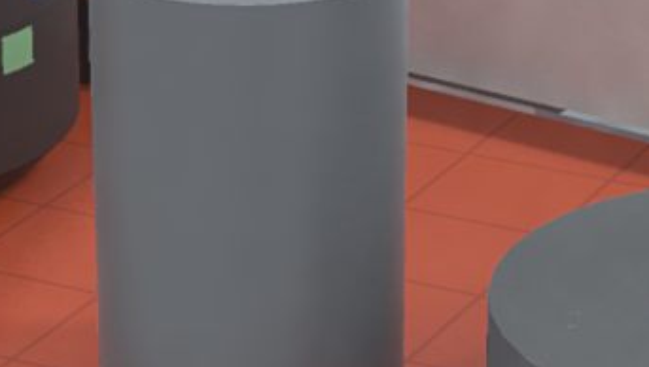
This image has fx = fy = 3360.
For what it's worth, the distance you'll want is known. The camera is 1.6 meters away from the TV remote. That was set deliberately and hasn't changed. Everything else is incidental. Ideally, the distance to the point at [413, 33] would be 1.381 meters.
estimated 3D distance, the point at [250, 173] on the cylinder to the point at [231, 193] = 0.003 meters
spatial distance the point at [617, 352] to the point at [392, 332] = 0.035 meters
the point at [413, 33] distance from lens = 0.477 meters
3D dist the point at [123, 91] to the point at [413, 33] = 0.121 meters
